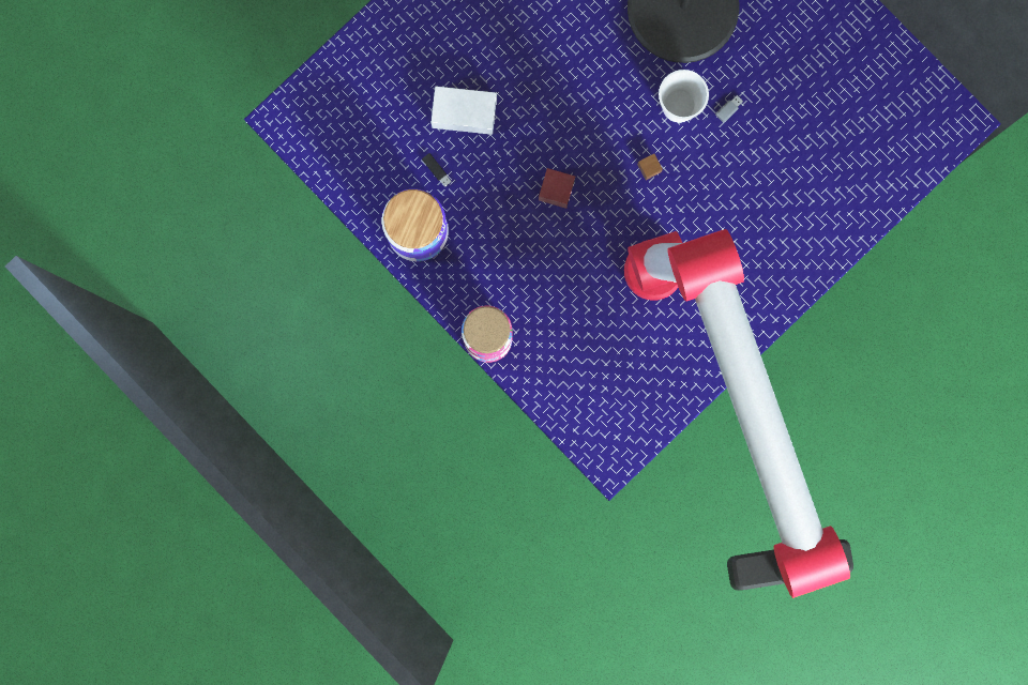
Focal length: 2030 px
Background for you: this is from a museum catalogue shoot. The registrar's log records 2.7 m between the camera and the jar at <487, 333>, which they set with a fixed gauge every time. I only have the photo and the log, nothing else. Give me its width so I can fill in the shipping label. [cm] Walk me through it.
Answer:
Depth = 270.0 cm, as given
Edge pixels: (462, 334), (511, 334)
Apparent size = 511 - 462 = 49 px
Physical size = depth * apparent size / focal length = 270.0 * 49 / 2030 = 6.5 cm
